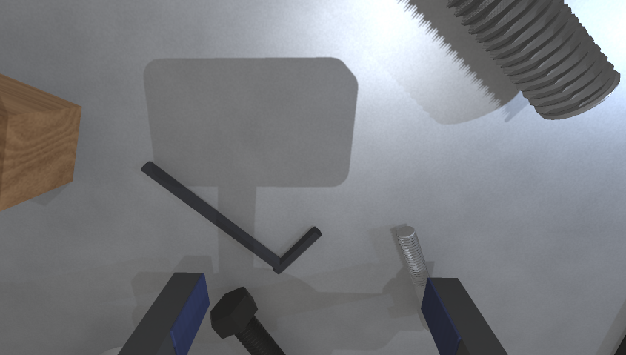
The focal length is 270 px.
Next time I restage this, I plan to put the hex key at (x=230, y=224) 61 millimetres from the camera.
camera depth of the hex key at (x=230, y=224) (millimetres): 116
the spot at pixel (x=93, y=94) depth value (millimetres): 102
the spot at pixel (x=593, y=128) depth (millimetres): 101
